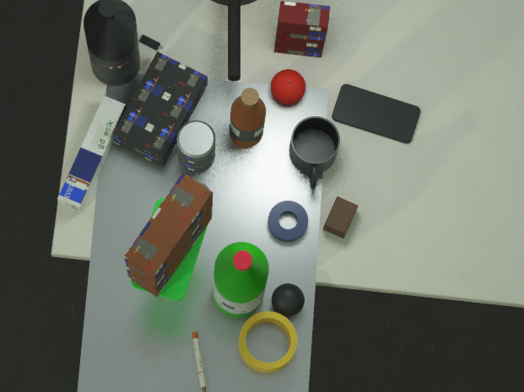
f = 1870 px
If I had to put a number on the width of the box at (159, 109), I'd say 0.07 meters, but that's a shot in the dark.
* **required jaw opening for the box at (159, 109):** 0.1 meters.
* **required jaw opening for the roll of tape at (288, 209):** 0.07 meters.
